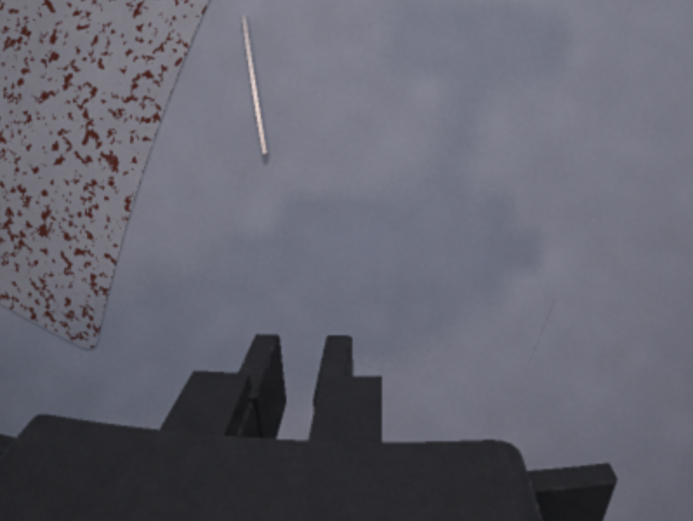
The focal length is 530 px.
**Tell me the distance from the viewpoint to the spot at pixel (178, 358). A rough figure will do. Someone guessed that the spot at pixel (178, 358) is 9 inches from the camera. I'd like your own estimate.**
roughly 10 inches

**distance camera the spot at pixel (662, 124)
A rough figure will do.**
roughly 8 inches

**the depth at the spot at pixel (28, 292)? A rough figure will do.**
roughly 10 inches

